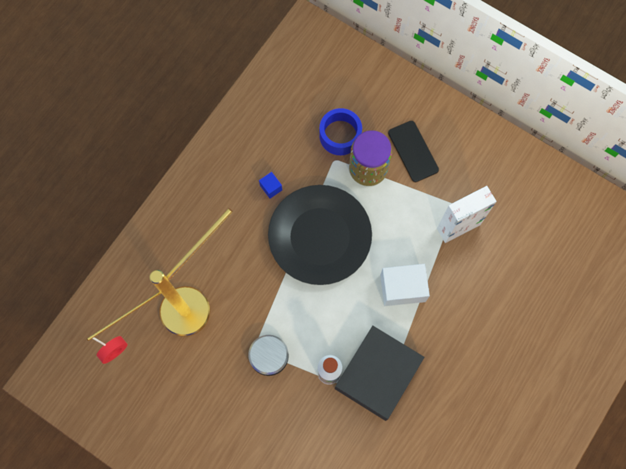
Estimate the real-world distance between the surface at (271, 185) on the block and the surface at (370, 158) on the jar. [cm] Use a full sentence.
The direct distance between the surface at (271, 185) on the block and the surface at (370, 158) on the jar works out to 24 cm.

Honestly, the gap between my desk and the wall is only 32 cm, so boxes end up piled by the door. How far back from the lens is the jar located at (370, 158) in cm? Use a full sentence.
The distance between the lens and the jar located at (370, 158) is 182 cm.

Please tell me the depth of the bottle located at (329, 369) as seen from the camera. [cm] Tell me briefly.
The depth of the bottle located at (329, 369) is 168 cm.

